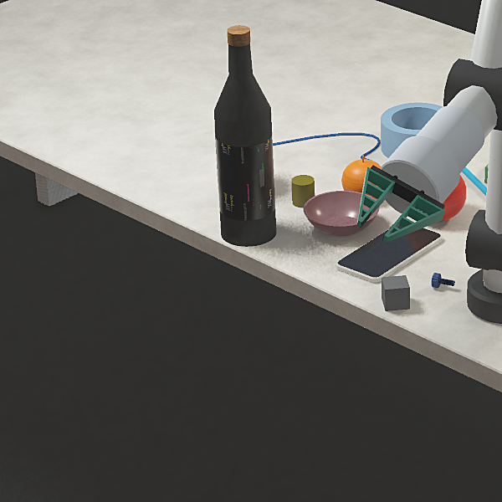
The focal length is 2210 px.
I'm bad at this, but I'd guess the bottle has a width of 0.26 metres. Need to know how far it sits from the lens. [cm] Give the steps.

True size ≈ 7.4 cm
Edge pixels: (215, 137), (271, 134)
Size in the image = √((271 - 215)² + (137 - 134)²) = 56 px
Distance from the camera = focal length · true size / size in the image = 2210 · 7.4 / 56 = 292.0 cm
